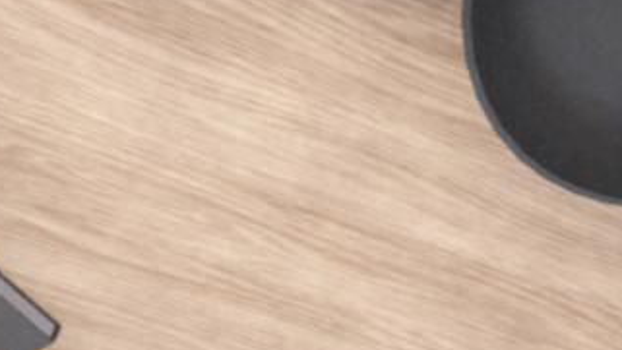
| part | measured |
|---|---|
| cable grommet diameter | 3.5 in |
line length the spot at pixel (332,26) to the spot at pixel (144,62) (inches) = 3
